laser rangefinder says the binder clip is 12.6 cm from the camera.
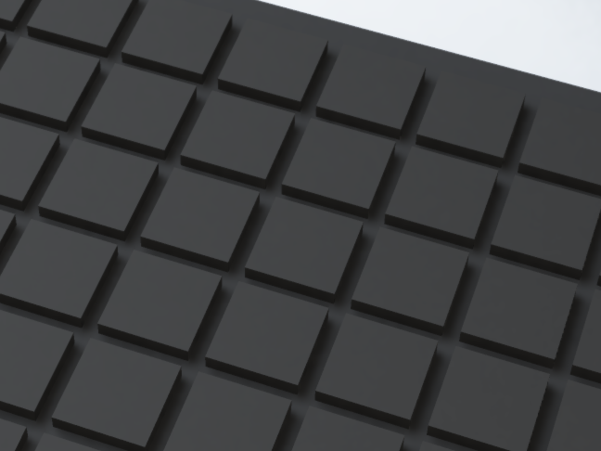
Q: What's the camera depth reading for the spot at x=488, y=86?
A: That's 34.5 cm.
